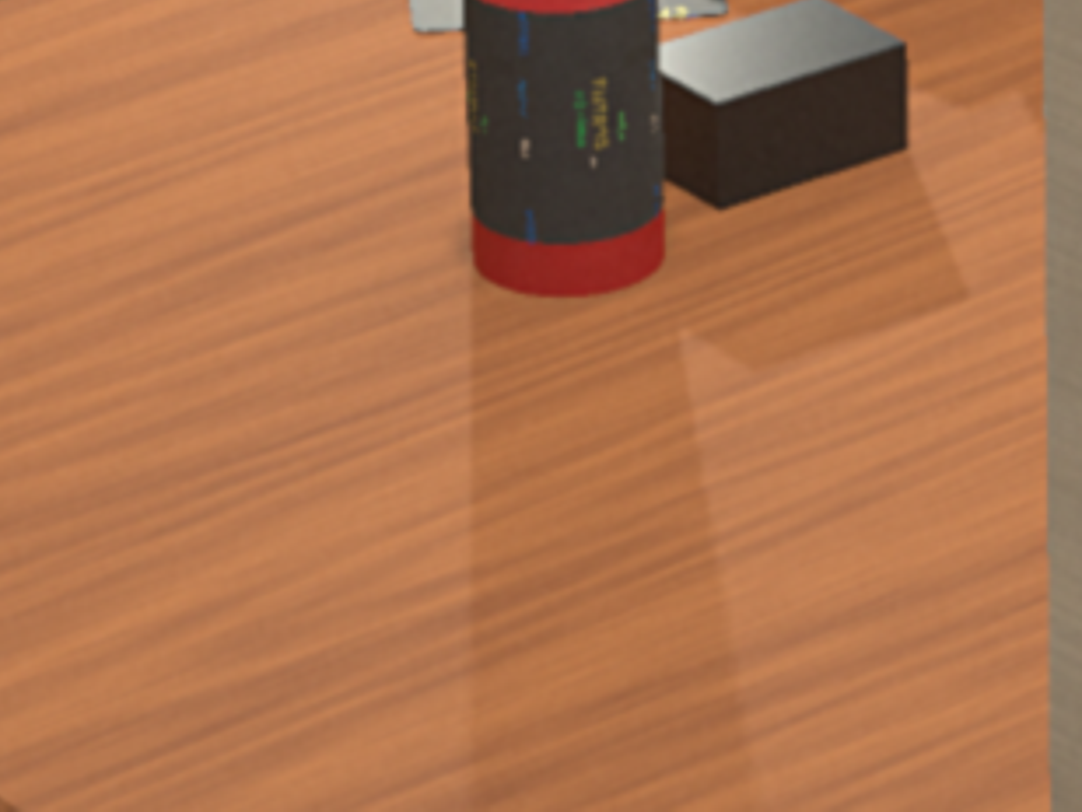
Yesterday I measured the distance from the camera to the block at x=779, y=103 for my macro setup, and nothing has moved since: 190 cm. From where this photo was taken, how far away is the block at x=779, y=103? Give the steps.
Distance = 190.0 cm (as stated)
No estimate is needed, so the answer is 190.0 cm.
